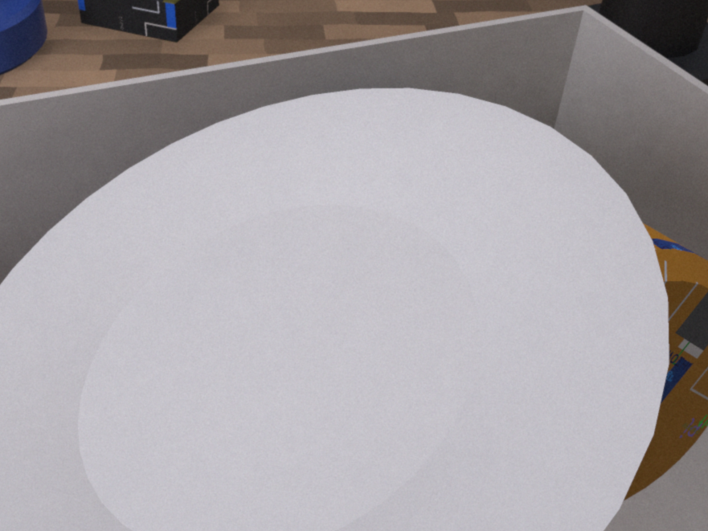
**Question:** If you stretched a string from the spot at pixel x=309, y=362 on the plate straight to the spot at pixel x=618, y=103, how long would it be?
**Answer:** 22.2cm

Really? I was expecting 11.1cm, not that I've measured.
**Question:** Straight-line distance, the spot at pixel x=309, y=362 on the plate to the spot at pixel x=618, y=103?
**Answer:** 22.2cm

